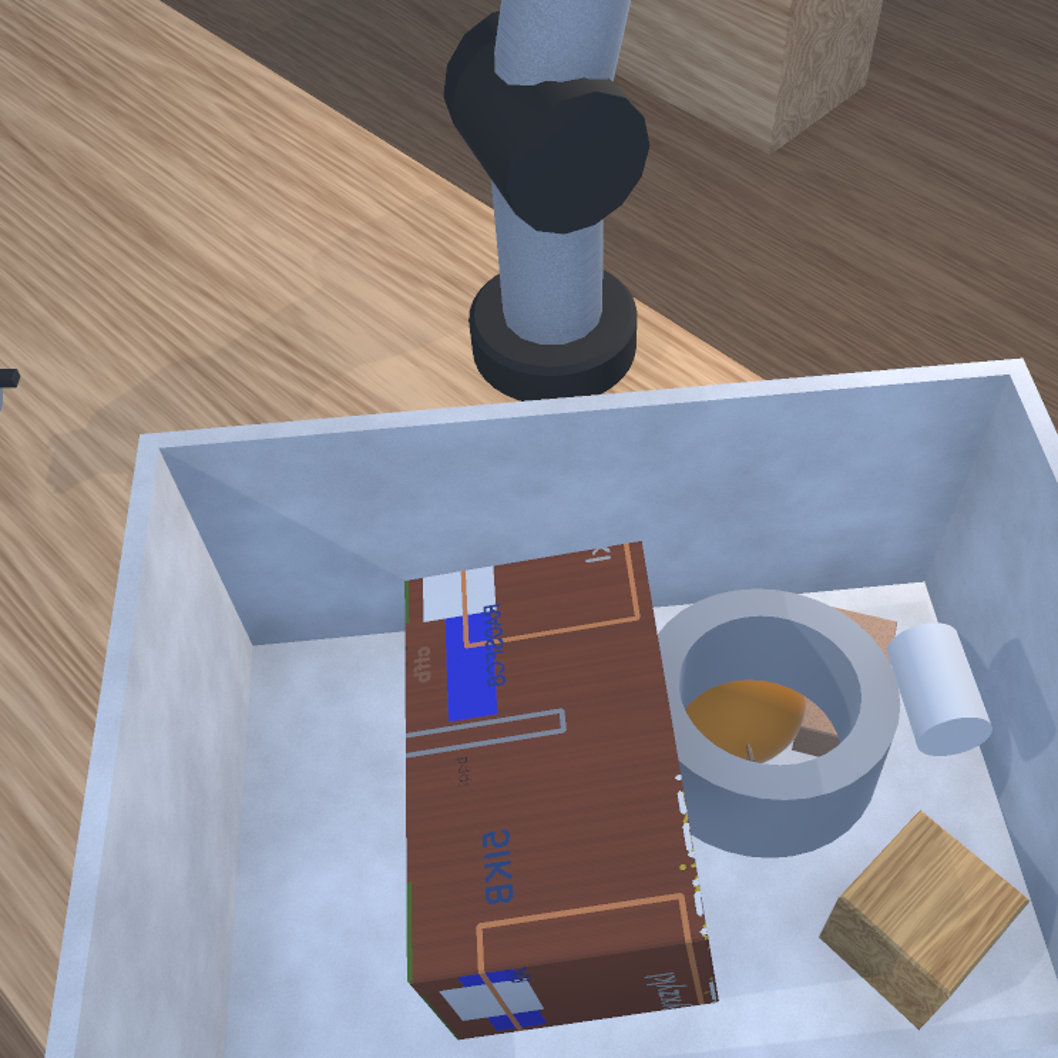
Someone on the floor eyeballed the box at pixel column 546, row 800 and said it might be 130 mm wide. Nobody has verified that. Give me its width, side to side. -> 93 mm
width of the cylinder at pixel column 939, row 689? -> 29 mm
